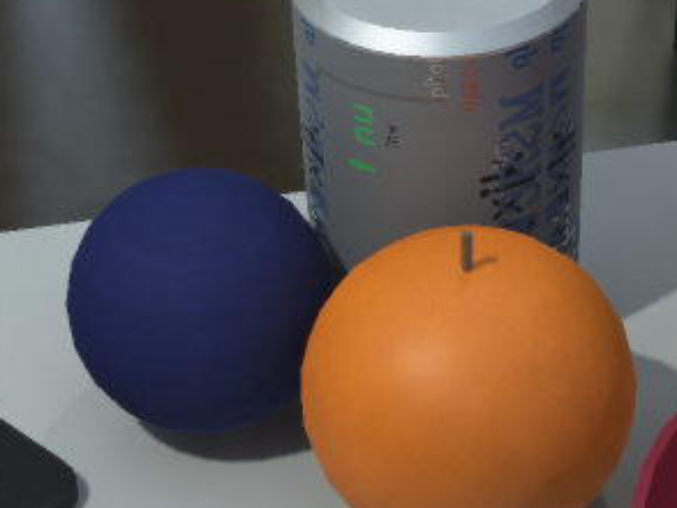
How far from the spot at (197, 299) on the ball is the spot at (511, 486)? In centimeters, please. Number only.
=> 9.1
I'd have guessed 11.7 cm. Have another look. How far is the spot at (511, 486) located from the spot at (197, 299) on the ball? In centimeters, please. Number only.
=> 9.1
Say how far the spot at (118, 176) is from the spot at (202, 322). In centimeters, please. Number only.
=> 161.1
